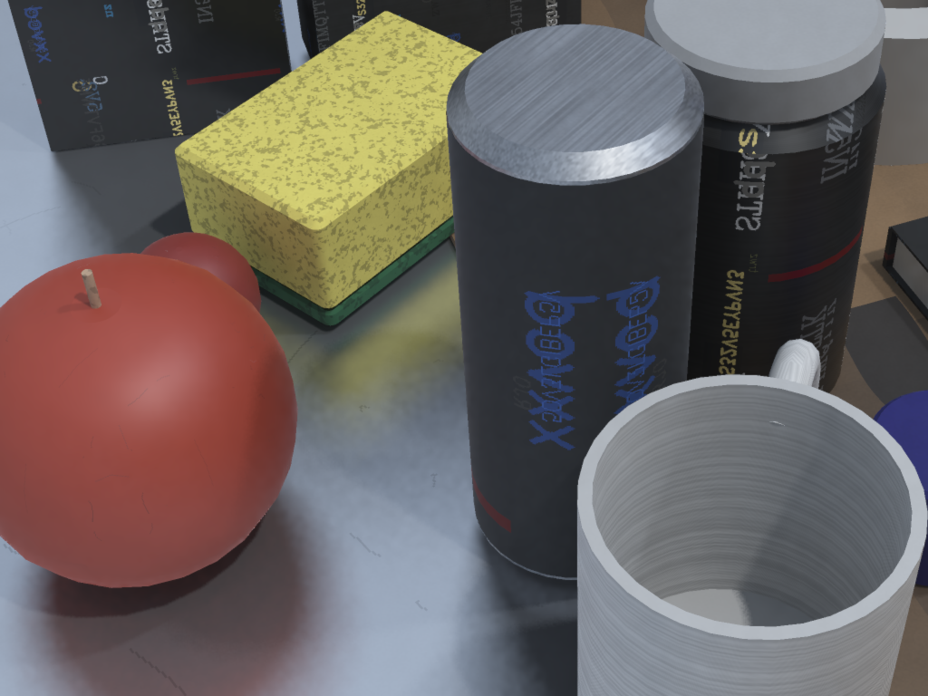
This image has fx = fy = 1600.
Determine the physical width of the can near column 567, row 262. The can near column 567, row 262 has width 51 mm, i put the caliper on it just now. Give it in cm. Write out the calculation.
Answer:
Real span = 5.1 cm (your figure)
There's nothing to calculate: the width is 5.1 cm.
